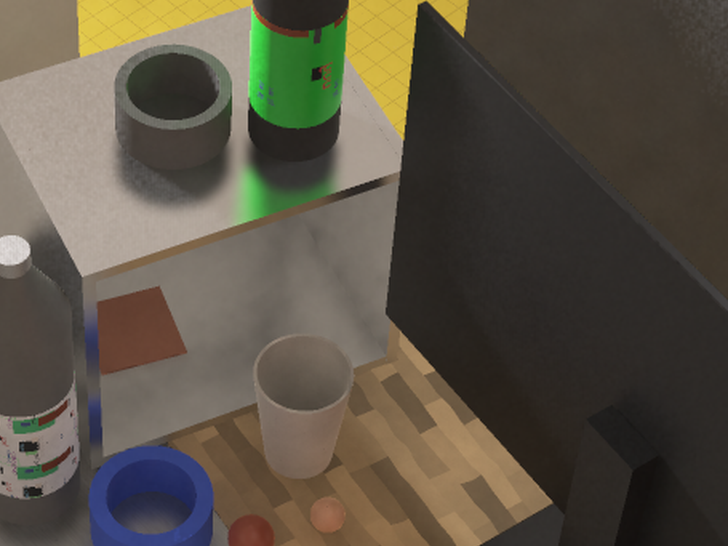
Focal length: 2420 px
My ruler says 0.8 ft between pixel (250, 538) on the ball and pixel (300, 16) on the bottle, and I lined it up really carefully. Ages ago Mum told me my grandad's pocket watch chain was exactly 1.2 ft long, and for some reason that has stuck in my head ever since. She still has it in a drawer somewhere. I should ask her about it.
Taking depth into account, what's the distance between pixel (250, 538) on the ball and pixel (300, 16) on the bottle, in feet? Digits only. 0.8
